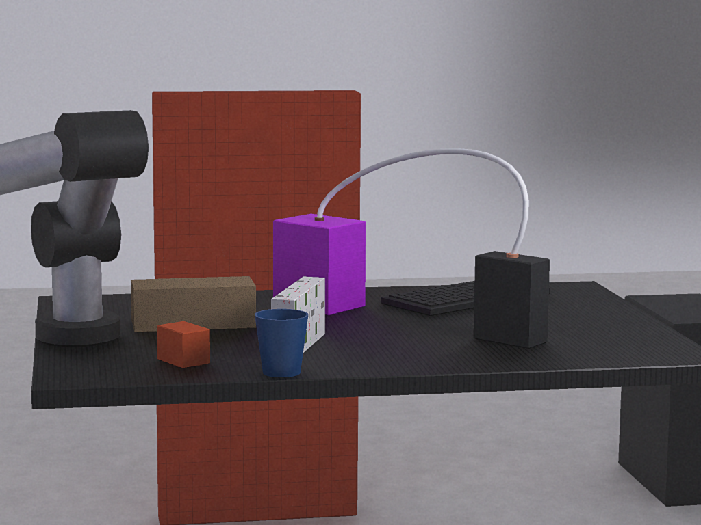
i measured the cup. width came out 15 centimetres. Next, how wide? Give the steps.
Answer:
Real size = 15.0 cm (your figure)
No estimate is needed, so the answer is 15.0 cm.
